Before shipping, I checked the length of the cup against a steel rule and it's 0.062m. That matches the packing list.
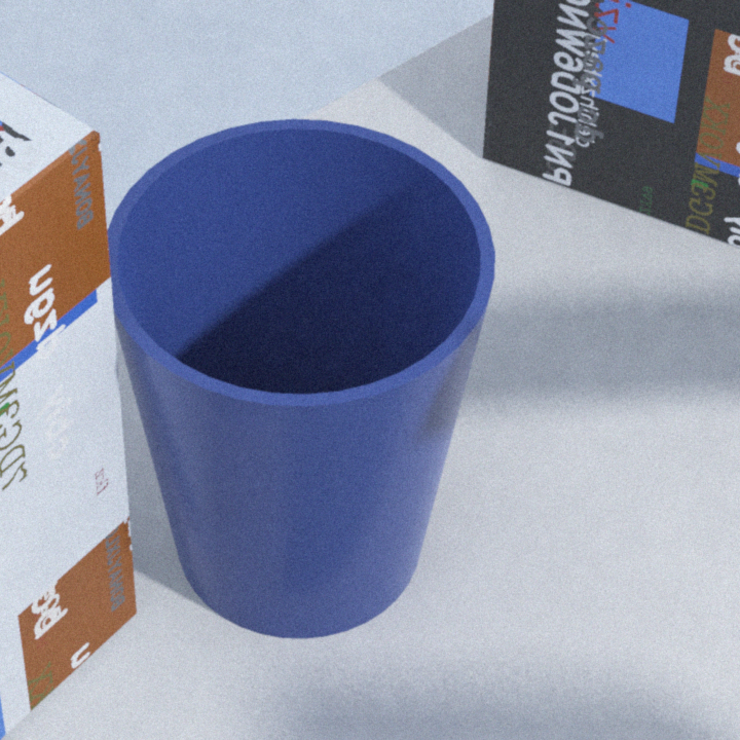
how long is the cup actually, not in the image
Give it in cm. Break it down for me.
Physical span = 6.2 cm, as given
Answer: 6.2 cm
